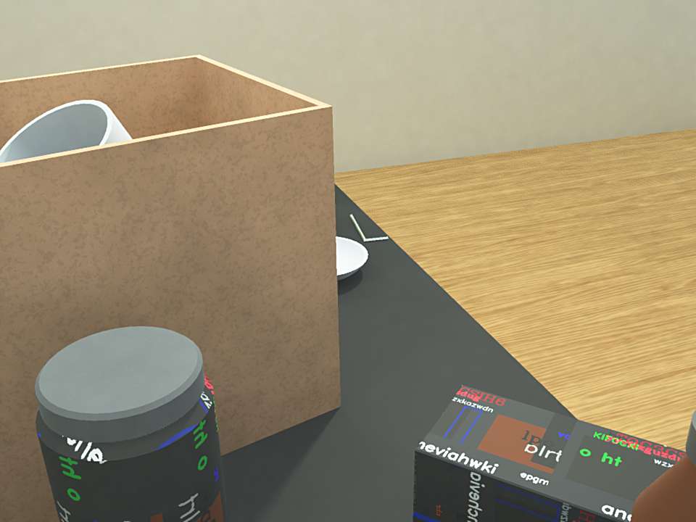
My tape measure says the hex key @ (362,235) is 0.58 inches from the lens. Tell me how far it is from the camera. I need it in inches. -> That 0.58 inches doesn't fit this picture. I'd estimate 31.7 inches.
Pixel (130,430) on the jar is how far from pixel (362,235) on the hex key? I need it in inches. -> 20.5 inches
